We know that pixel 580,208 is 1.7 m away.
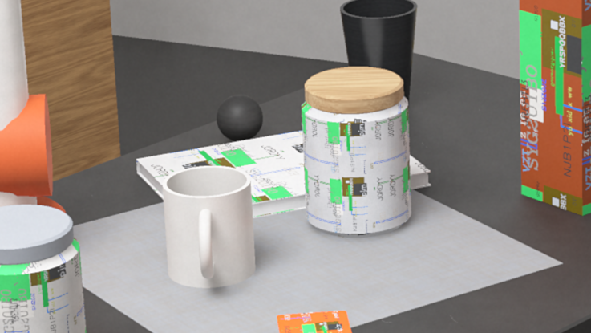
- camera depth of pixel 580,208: 1.7 m
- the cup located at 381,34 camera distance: 1.87 m
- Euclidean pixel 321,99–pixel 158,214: 0.15 m
